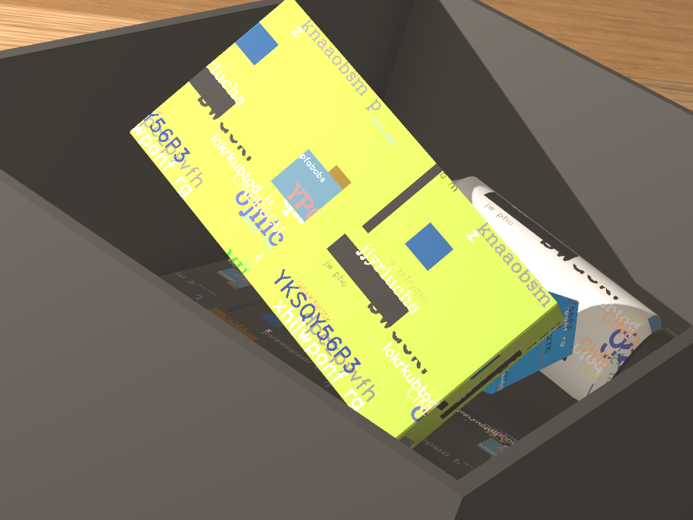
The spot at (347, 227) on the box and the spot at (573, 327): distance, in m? 0.151
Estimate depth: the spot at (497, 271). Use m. 0.659
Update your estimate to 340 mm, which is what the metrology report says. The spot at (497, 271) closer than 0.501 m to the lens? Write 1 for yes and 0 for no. 1
